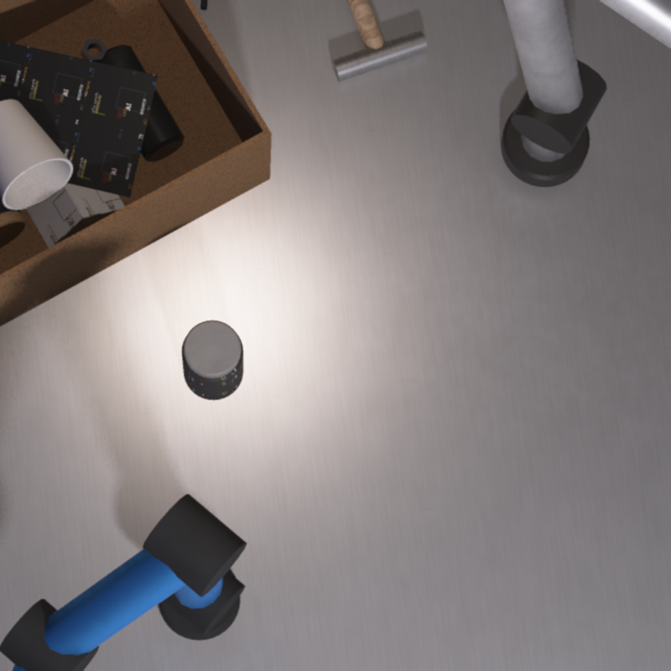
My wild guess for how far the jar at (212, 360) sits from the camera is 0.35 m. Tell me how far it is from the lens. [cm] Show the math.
Physical span ≈ 6.6 cm
Edges: (182, 361), (243, 358)
Span in pixels = √((243 - 182)² + (361 - 358)²) = 61 px
Focal length ≈ 2660 px
Depth = focal length × physical span / span in pixels = 2660 × 6.6 / 61 = 287.8 cm
